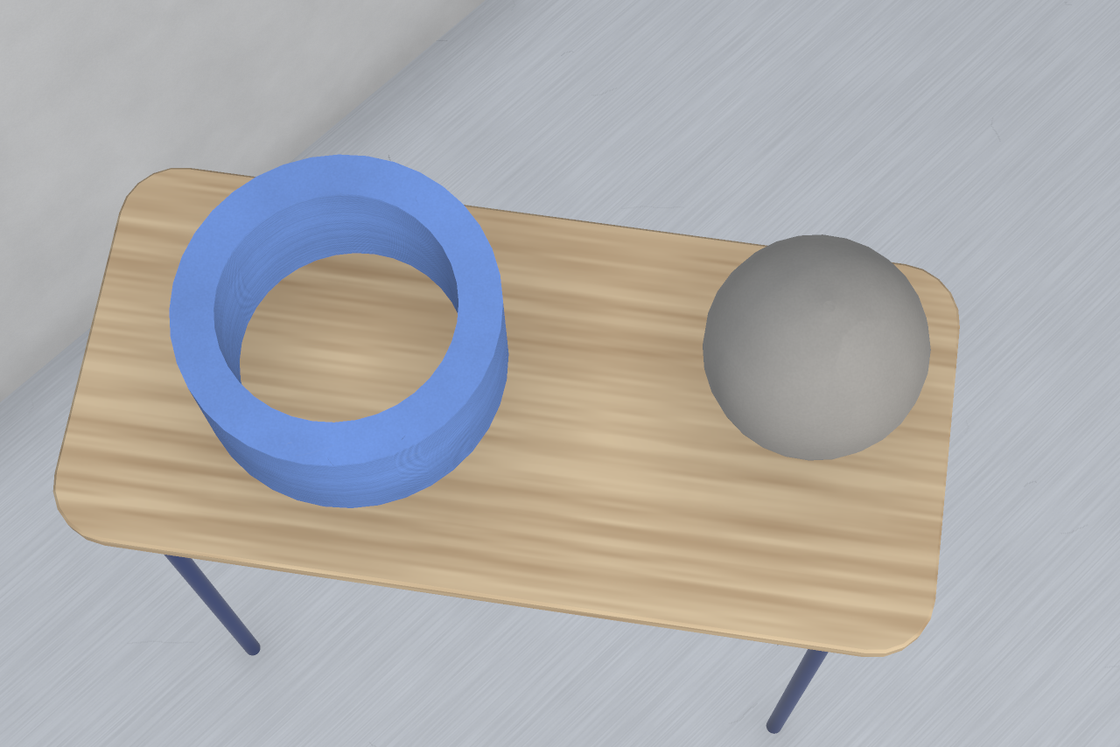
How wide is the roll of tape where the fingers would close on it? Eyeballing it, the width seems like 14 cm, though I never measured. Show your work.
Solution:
Depth: about 59.4 cm
Edges: (173, 350), (503, 313)
Size in the image = sqrt((503 - 173)^2 + (350 - 313)^2) = 332 px
Focal length: about 1930 px
Physical size = depth * size in the image / focal length = 59.4 * 332 / 1930 = 10.2 cm
